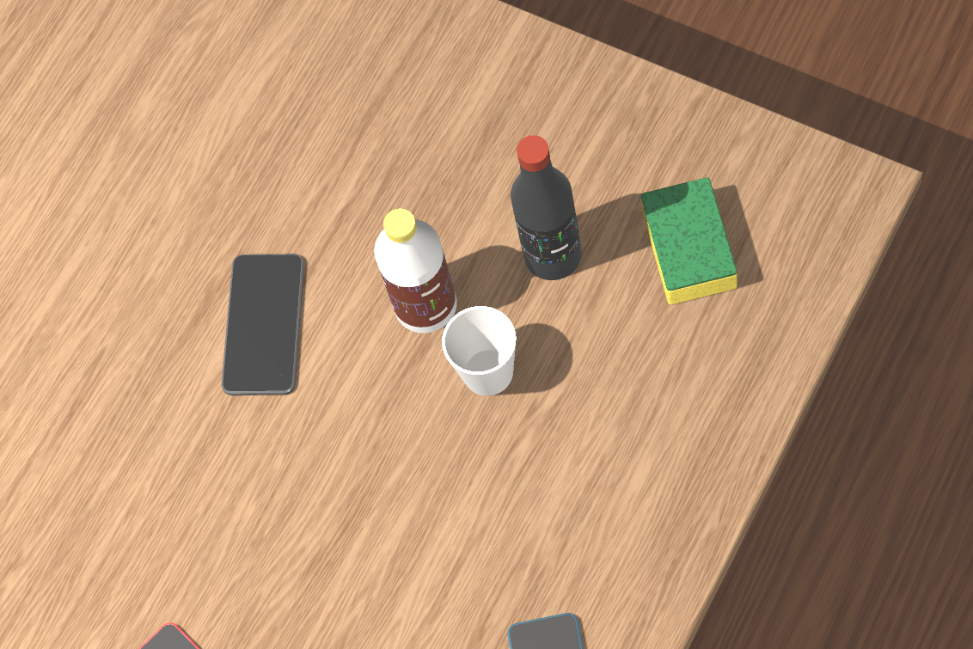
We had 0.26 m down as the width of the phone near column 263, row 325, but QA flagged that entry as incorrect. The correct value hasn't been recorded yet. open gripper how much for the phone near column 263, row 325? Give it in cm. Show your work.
Distance from the camera ≈ 239.6 cm
Edge pixels: (226, 321), (299, 327)
Apparent size = √((299 − 226)² + (327 − 321)²) = 73 px
Focal length ≈ 2350 px
Actual size = distance from the camera × apparent size / focal length = 239.6 × 73 / 2350 = 7.4 cm
